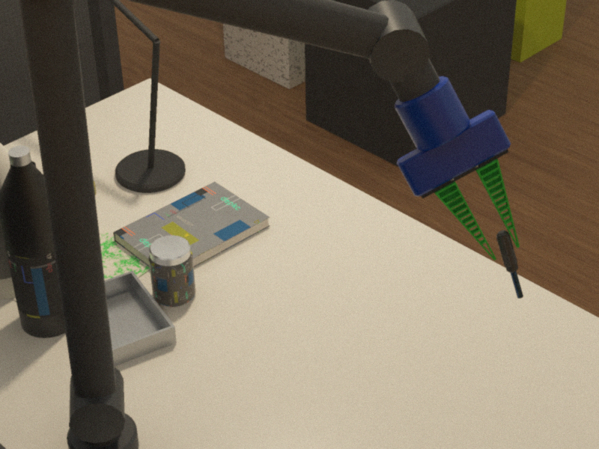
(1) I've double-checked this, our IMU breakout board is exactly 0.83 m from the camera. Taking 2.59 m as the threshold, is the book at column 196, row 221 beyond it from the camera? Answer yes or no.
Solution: No.
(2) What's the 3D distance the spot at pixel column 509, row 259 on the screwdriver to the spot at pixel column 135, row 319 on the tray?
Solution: 0.62 m.
